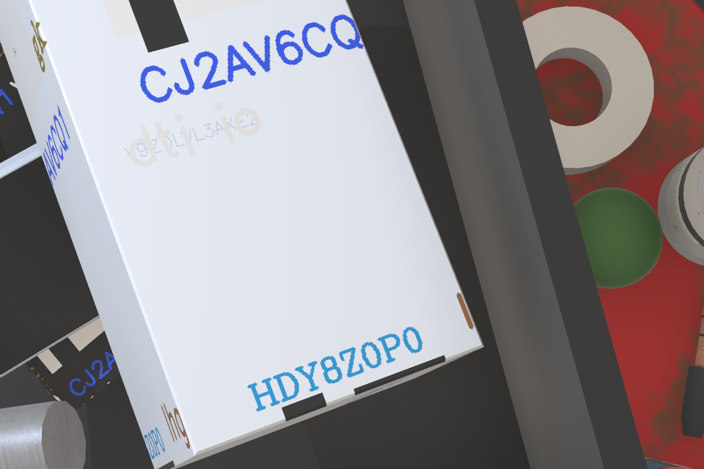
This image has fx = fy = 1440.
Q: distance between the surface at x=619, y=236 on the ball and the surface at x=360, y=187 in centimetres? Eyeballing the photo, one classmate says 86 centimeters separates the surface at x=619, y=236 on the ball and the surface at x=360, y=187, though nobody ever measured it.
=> about 14.5 centimeters
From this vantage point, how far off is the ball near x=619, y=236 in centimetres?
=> about 54.6 centimeters
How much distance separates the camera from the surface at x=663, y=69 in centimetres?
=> about 59.4 centimeters
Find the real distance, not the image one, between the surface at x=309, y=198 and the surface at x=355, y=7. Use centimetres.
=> about 17.6 centimeters
